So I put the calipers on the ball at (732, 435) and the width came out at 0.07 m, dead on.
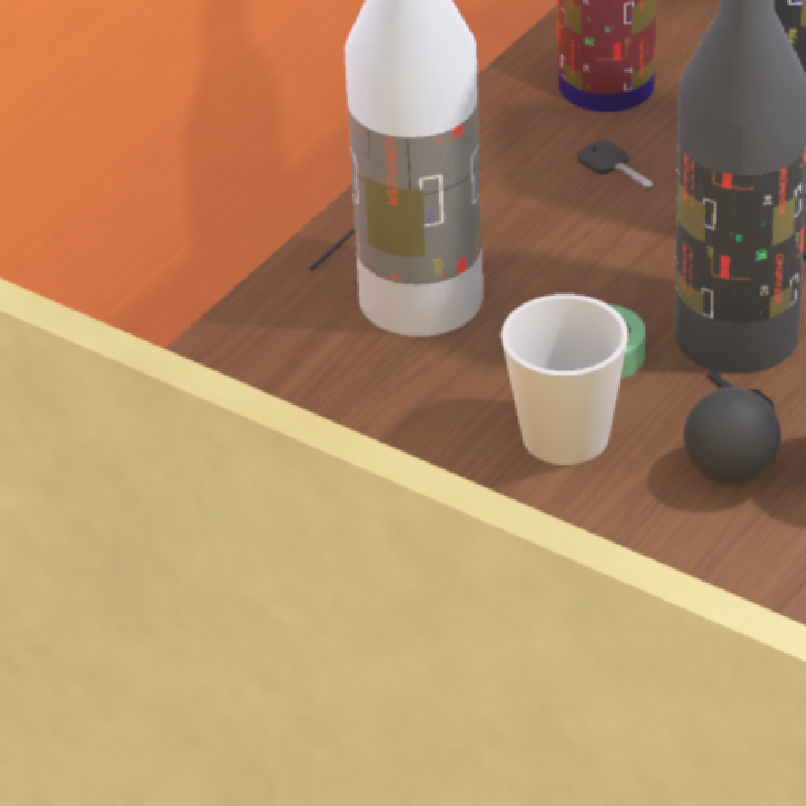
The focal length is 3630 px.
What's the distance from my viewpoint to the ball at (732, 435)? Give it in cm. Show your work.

Real size = 7.0 cm, as given
Edge pixels: (683, 436), (779, 436)
Size in the image = 779 - 683 = 96 px
Depth = focal length * real size / size in the image = 3630 * 7.0 / 96 = 264.7 cm
